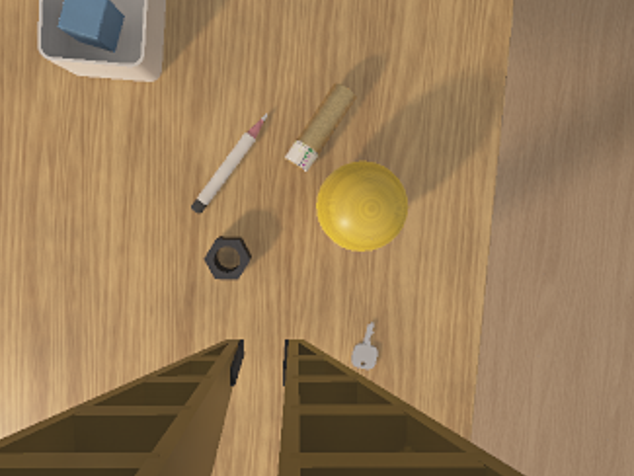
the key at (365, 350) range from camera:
33.4 cm.
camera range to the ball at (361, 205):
25.2 cm.
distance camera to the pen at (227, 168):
29.5 cm.
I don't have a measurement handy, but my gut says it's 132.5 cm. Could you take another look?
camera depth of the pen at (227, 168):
29.5 cm.
